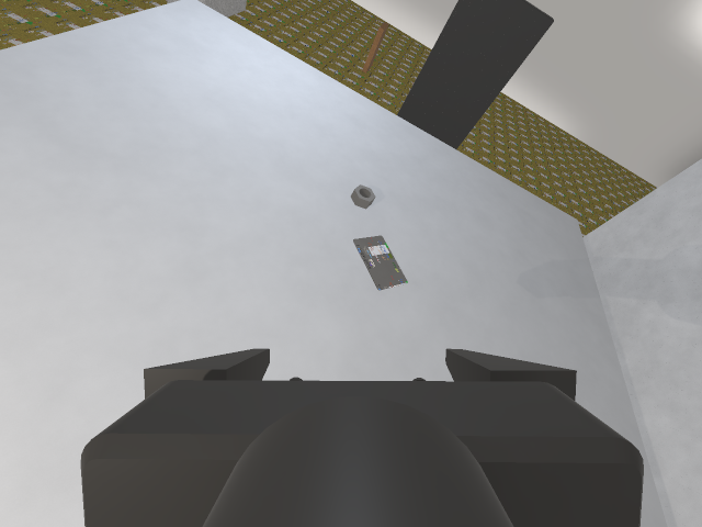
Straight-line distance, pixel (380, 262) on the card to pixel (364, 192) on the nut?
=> Roughly 0.13 meters.
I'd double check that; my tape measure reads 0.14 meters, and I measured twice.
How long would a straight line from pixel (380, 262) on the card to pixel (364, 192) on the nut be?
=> 0.14 meters.
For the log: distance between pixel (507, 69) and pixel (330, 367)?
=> Roughly 2.613 meters.
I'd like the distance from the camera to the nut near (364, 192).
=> Roughly 0.555 meters.
